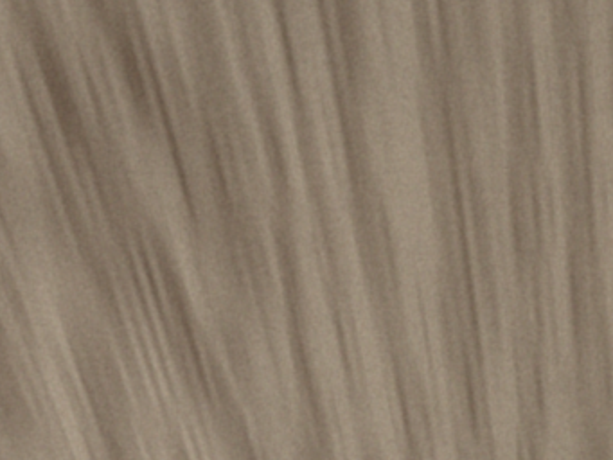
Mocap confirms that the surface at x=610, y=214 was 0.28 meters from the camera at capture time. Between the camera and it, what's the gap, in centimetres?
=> The range from the camera to the surface at x=610, y=214 is 28cm.
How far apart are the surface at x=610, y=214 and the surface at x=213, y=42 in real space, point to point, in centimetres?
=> Taking depth into account, the surface at x=610, y=214 and the surface at x=213, y=42 are 8.4cm apart.
